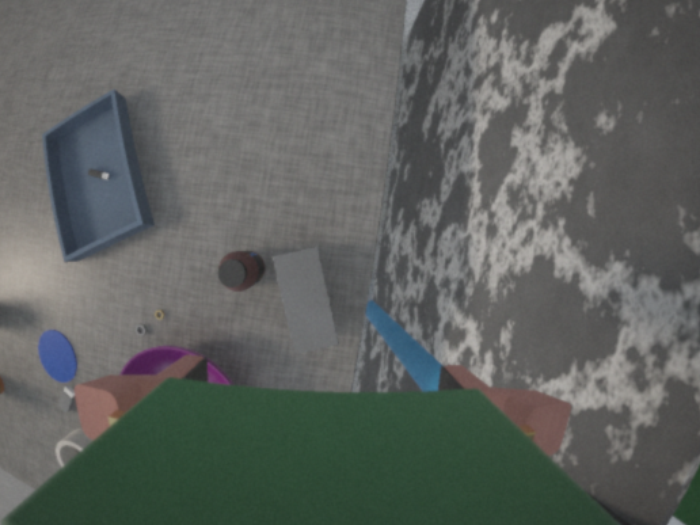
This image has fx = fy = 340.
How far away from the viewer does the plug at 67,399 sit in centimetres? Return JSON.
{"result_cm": 40.3}
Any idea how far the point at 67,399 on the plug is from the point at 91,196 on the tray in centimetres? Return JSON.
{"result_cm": 34.1}
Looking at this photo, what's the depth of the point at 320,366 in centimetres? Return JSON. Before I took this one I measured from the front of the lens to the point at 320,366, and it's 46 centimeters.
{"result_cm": 46}
